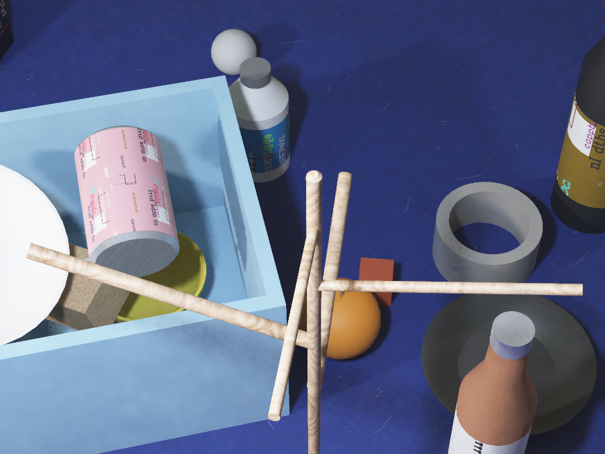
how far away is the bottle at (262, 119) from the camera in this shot Roughly 1.193 meters
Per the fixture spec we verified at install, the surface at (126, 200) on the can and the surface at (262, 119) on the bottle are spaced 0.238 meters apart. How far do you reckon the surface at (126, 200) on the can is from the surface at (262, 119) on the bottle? 0.238 meters
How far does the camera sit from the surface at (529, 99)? Roughly 1.333 meters
